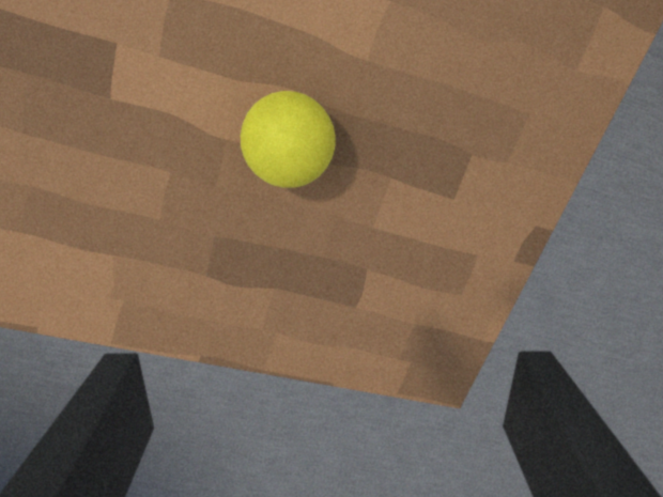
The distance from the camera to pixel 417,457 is 147.9 cm.
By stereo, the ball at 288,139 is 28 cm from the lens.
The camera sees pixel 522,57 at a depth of 33.6 cm.
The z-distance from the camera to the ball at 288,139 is 28 cm.
